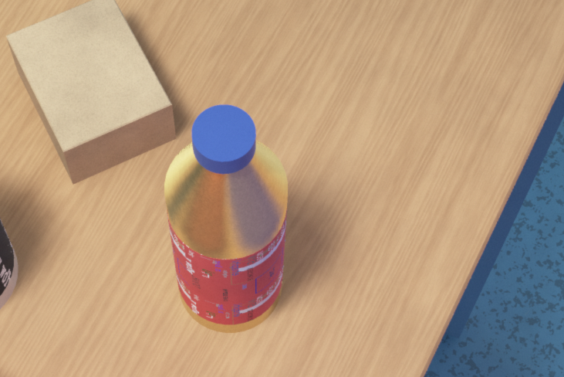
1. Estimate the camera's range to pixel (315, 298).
Depth: 755 mm.
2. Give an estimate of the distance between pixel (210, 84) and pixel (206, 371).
Looks like 194 mm.
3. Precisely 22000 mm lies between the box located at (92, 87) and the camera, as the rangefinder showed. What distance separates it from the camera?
Roughly 761 mm. The 22000 mm figure must have the wrong number or unit.
